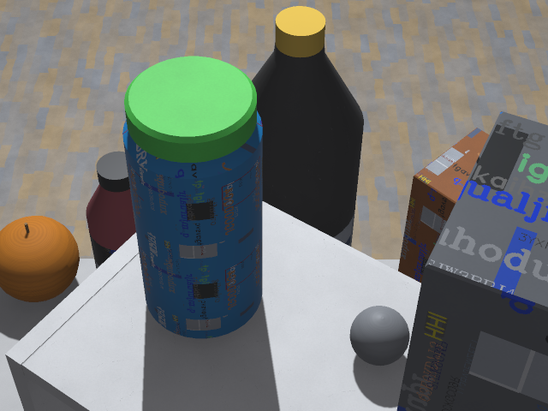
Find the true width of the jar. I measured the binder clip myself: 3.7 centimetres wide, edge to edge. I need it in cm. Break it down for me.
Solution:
Depth ≈ 44.3 cm
Edges: (131, 197), (262, 197)
Size in the image = 262 − 131 = 131 px
Focal length ≈ 970 px
Physical size = depth × size in the image ÷ focal length = 44.3 × 131 ÷ 970 = 6.0 cm
